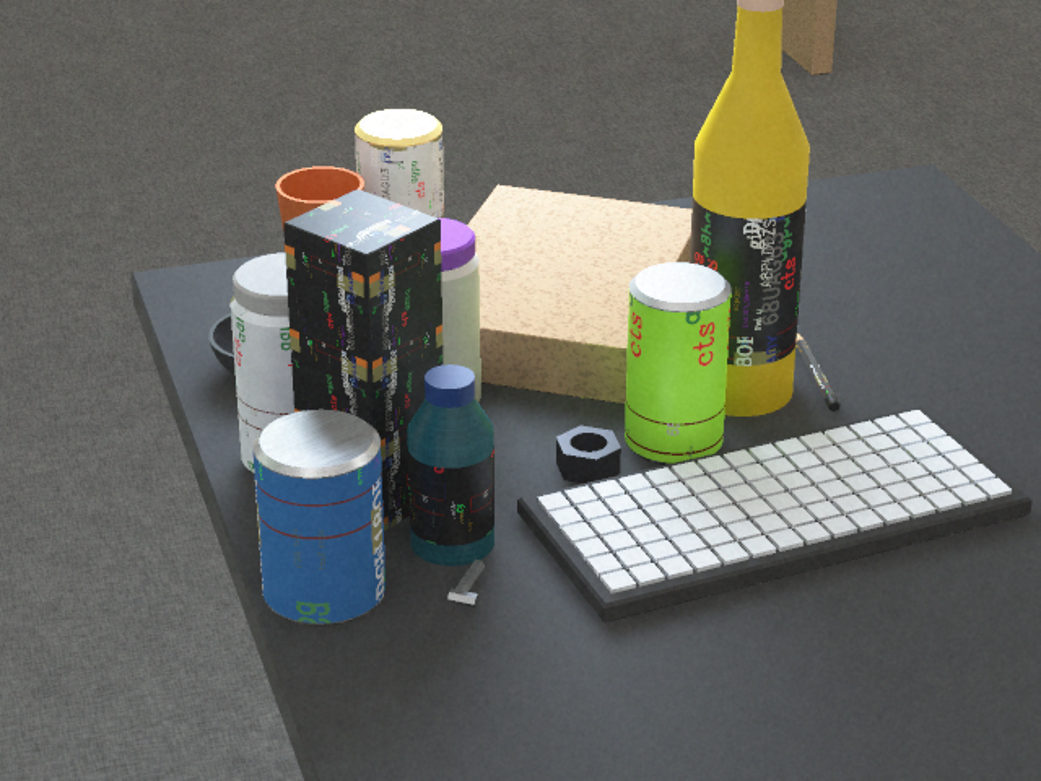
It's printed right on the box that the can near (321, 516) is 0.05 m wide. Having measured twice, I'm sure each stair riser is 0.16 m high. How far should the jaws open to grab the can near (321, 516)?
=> 0.05 m
